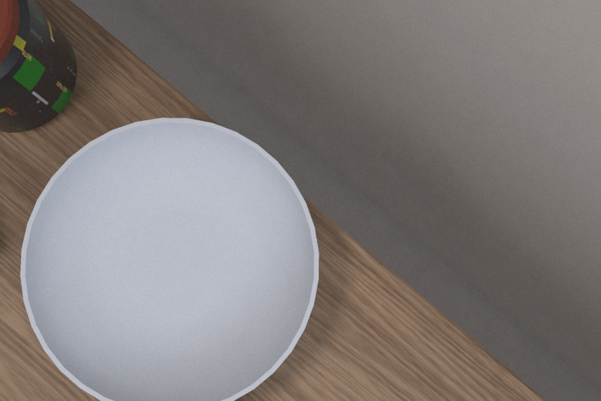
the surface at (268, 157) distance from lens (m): 0.5
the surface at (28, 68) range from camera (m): 0.457
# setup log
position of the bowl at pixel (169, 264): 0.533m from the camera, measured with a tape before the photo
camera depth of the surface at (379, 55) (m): 0.71
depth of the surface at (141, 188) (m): 0.533
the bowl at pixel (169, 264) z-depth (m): 0.533
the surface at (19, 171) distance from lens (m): 0.541
